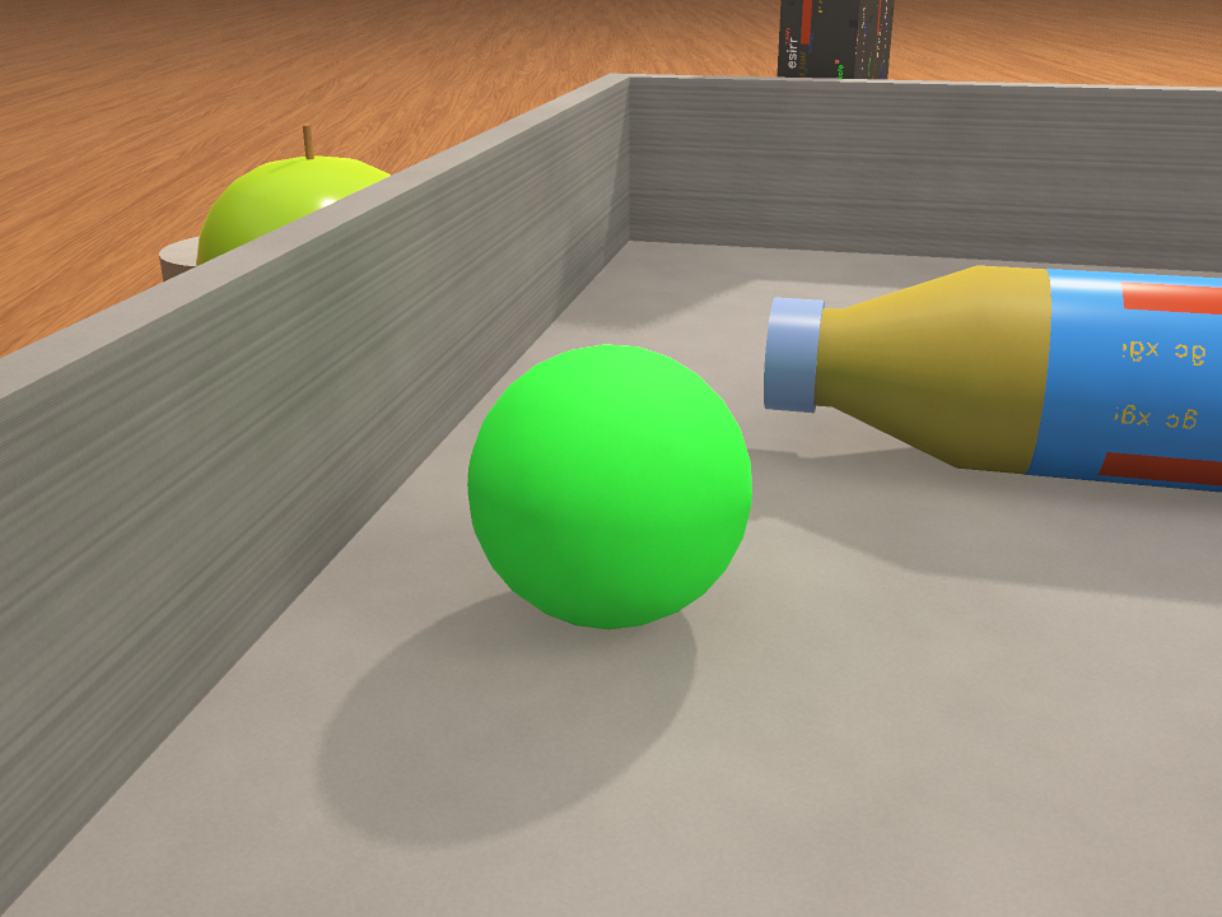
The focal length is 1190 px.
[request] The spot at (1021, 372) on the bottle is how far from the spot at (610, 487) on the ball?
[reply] Looks like 0.122 m.
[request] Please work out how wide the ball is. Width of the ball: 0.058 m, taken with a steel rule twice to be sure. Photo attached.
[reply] 0.058 m wide.
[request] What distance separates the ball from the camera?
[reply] That's 0.227 m.
